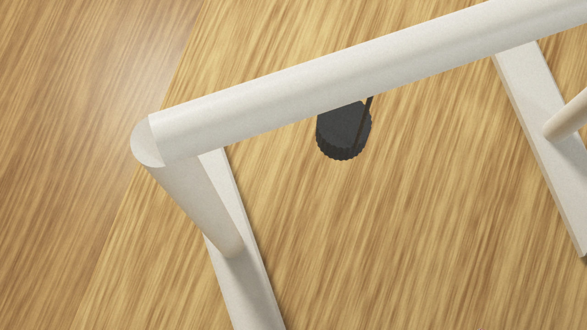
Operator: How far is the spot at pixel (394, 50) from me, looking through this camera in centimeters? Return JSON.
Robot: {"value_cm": 21.6}
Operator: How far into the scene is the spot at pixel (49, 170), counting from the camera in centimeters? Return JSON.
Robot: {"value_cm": 138.8}
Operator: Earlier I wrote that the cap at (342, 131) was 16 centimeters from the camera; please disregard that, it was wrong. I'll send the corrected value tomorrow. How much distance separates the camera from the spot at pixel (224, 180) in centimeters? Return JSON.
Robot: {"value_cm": 47.4}
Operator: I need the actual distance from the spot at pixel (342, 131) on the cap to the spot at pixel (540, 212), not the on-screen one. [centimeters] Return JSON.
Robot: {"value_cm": 21.7}
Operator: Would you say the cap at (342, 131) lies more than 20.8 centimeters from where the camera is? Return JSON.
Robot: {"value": true}
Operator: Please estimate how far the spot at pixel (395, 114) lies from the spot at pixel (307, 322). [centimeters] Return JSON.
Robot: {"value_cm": 14.8}
